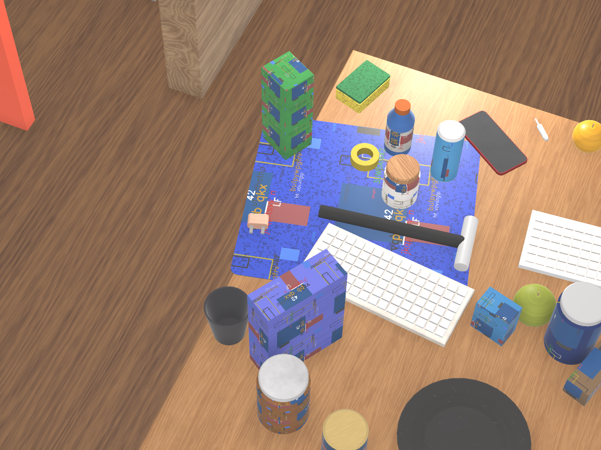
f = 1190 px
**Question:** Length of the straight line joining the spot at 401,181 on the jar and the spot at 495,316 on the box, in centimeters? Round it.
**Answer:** 32 cm

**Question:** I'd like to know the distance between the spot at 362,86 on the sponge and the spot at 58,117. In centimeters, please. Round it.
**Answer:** 137 cm

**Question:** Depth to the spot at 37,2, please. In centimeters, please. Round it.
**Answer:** 375 cm

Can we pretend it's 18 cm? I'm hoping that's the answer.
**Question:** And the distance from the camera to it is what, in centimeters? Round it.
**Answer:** 375 cm

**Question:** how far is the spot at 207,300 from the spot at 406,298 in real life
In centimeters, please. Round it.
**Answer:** 36 cm

